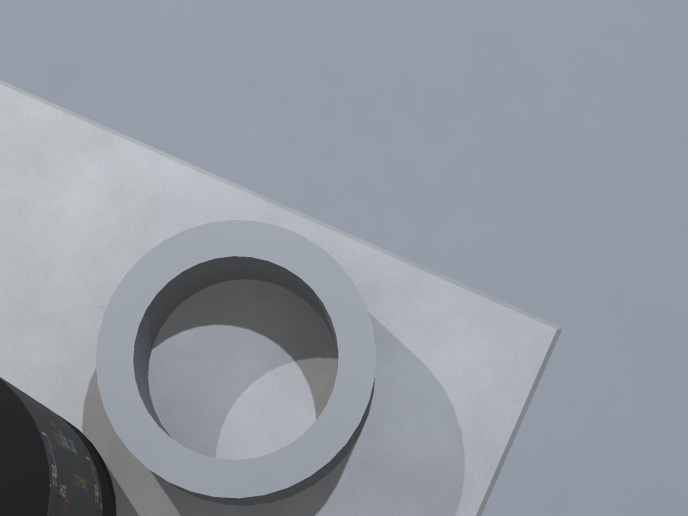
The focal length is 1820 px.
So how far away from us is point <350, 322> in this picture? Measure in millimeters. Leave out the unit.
676

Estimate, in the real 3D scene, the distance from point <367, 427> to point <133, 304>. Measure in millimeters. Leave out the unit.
108

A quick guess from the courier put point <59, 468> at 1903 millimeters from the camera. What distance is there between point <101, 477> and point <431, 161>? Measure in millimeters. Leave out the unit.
734

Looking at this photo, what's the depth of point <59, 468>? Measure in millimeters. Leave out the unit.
581

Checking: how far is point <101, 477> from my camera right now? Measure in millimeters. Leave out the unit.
682

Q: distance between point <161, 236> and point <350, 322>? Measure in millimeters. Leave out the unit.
100

